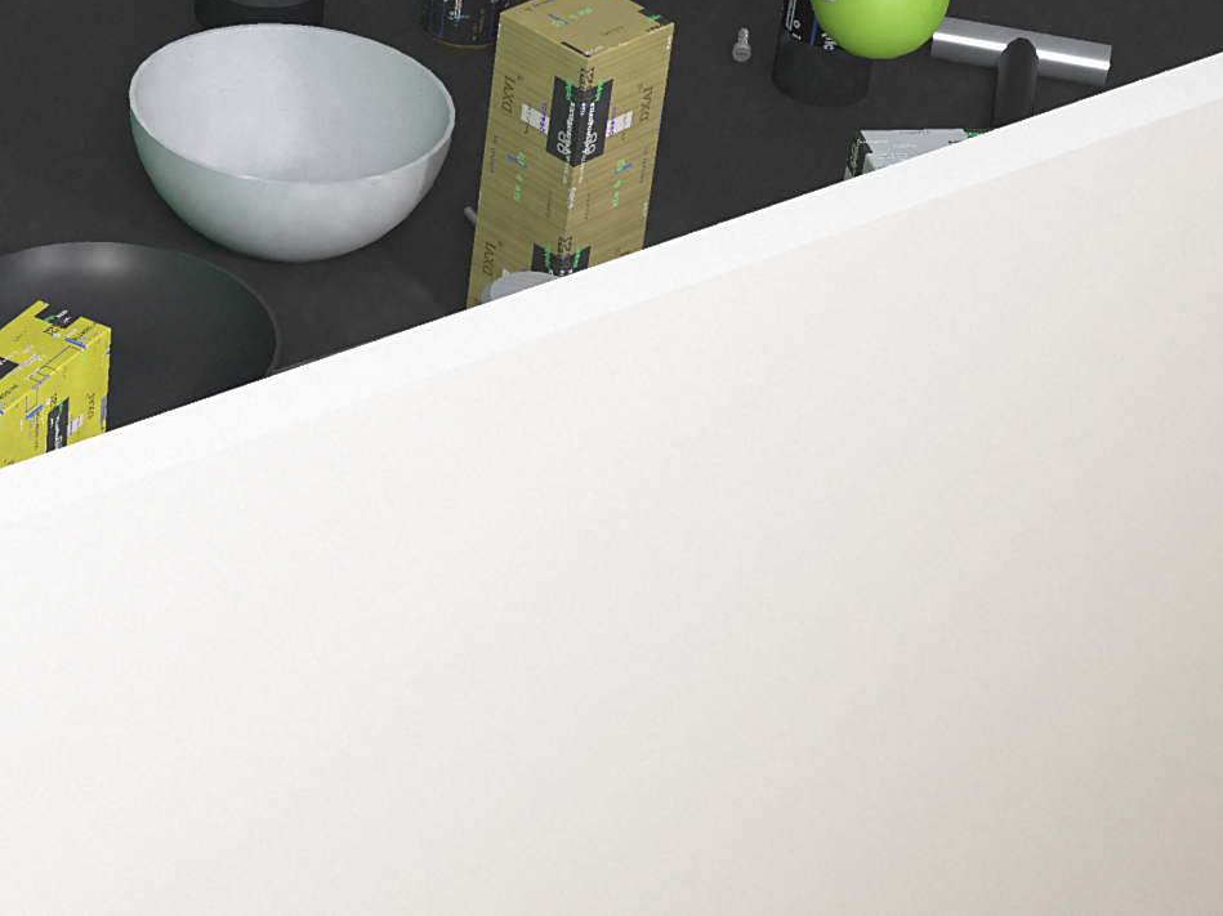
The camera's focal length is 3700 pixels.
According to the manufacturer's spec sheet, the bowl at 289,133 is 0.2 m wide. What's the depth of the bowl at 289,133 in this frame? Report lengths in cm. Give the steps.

Physical span = 20.0 cm, as given
Opposite edges: (135, 142), (449, 142)
Apparent span = 449 - 135 = 314 px
Depth = focal length × physical span / apparent span = 3700 × 20.0 / 314 = 235.7 cm
